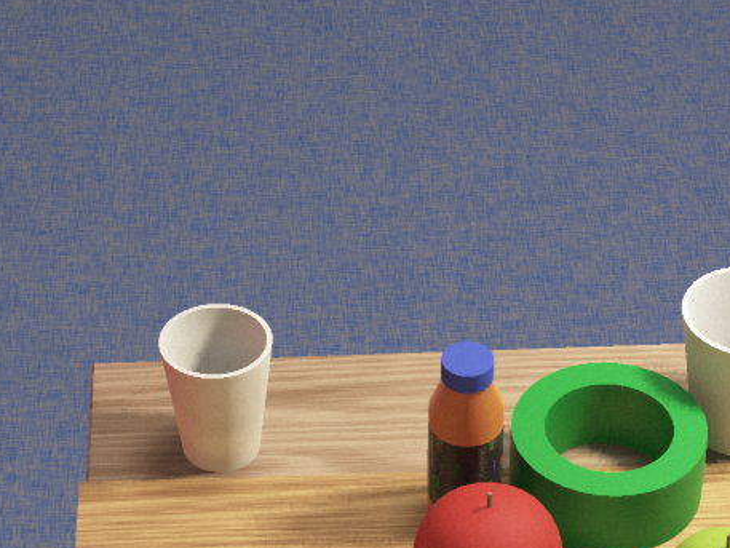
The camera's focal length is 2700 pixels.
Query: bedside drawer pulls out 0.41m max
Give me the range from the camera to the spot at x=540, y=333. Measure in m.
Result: Approximately 2.87m
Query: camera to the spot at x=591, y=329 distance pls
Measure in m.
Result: Approximately 2.87m
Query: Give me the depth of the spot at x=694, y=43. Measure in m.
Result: Approximately 3.28m
